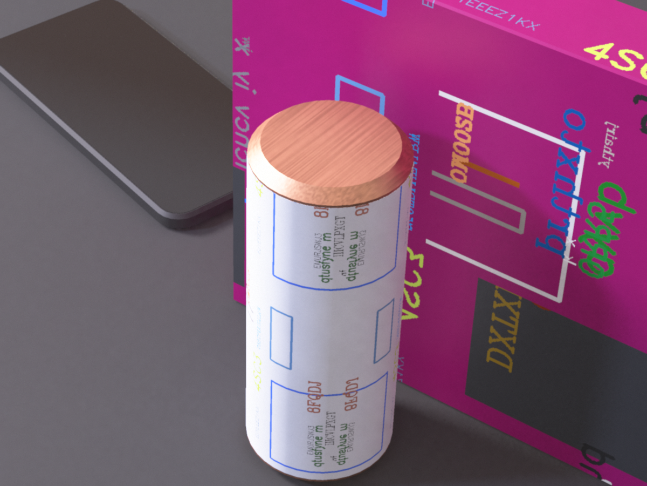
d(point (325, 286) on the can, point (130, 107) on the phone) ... 0.244 metres.
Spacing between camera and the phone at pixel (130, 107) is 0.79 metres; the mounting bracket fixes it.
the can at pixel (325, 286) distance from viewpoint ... 0.573 metres.
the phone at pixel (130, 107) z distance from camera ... 0.79 metres.
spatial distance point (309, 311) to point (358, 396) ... 0.045 metres.
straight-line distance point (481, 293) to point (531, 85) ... 0.093 metres.
